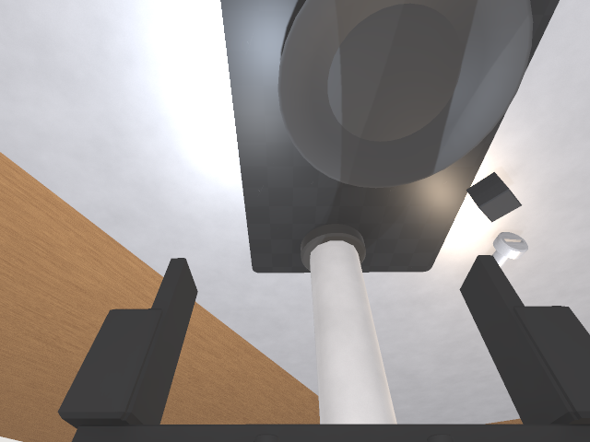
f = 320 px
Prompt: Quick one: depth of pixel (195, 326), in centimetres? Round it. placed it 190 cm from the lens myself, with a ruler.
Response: 190 cm

